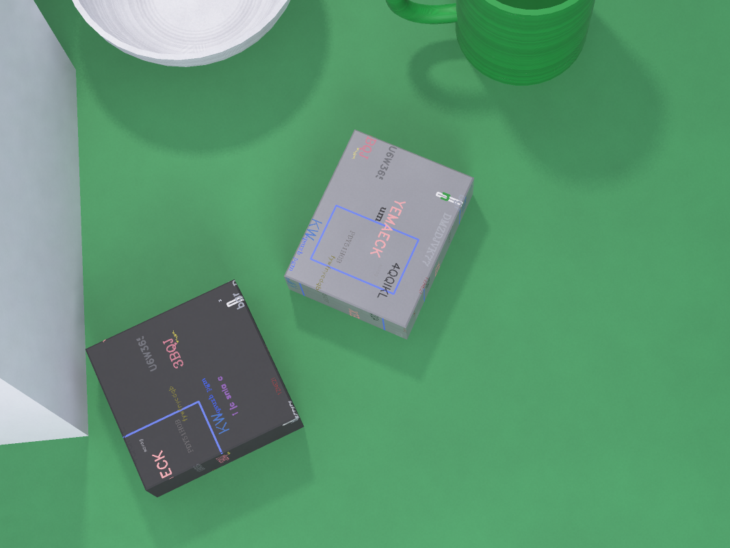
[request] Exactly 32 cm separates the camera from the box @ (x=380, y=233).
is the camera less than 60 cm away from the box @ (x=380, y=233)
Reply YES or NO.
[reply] YES
